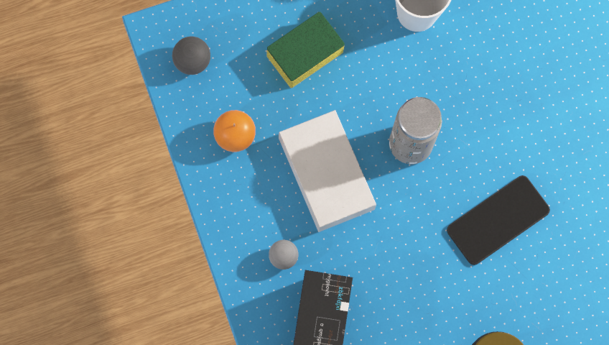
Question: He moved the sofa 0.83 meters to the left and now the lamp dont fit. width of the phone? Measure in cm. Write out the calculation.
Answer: Distance ≈ 257.8 cm
Opposite edges: (484, 200), (512, 239)
Size in the image = √((512 − 484)² + (239 − 200)²) = 48 px
Focal length ≈ 1760 px
Real size = distance × size in the image ÷ focal length = 257.8 × 48 ÷ 1760 = 7.0 cm
